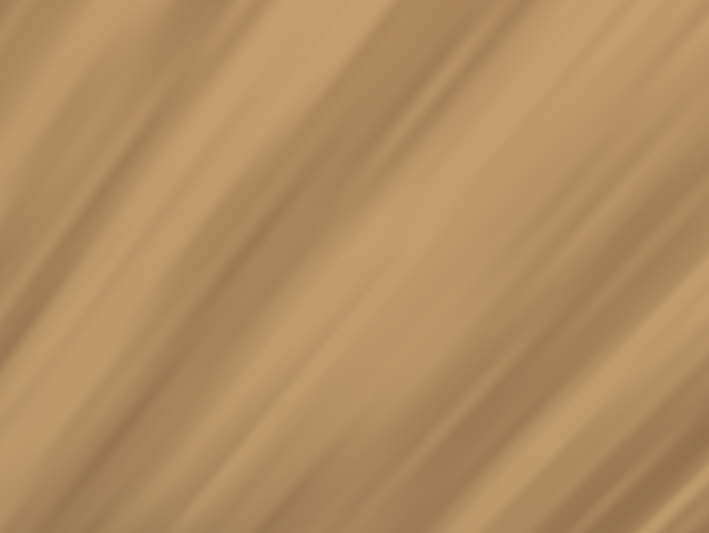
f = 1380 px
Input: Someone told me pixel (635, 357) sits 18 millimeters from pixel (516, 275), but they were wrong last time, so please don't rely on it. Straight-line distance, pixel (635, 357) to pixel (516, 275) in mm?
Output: 14 millimeters.
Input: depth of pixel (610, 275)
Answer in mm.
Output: 130 millimeters.
